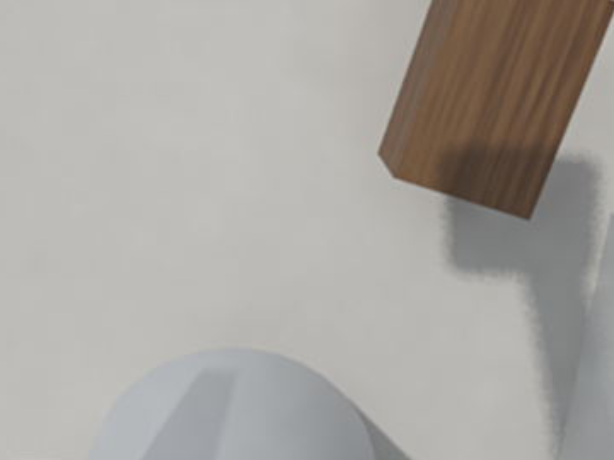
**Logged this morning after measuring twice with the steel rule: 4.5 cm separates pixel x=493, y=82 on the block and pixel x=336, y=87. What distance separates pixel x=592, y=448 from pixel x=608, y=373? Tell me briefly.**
It comes to 2.2 cm.

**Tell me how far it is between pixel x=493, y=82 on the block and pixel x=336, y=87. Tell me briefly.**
It's 4.5 cm.

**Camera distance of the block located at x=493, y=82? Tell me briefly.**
That's 19 cm.

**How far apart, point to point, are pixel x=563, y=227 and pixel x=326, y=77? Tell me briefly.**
It comes to 7.8 cm.

